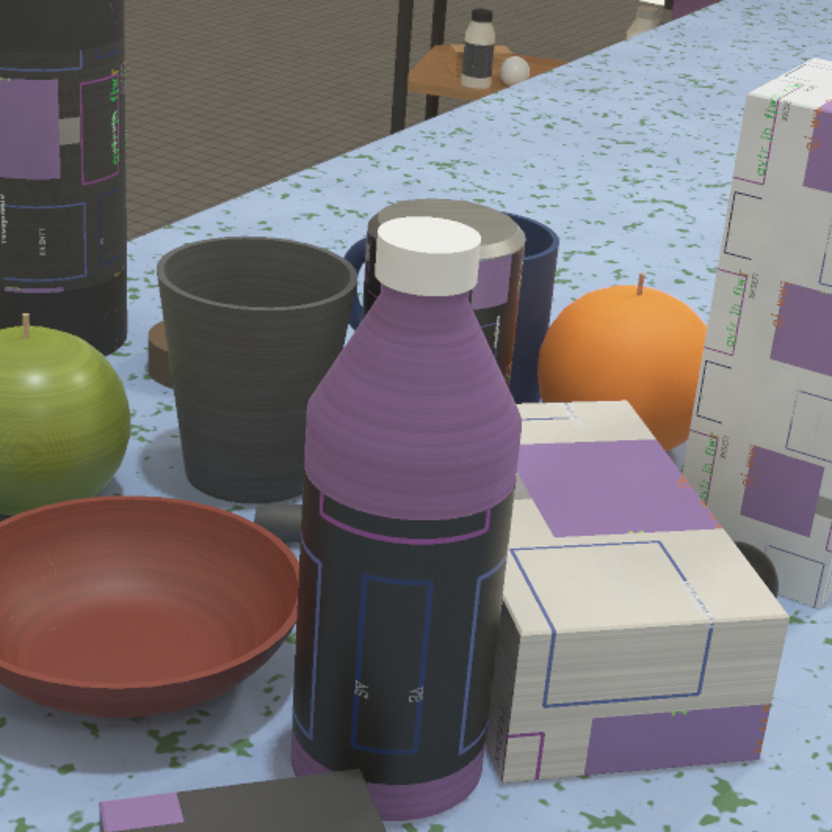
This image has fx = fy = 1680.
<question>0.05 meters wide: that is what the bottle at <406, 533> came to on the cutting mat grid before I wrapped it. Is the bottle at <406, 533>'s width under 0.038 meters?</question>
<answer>No.</answer>
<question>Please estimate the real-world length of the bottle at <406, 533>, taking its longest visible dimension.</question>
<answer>0.147 meters.</answer>
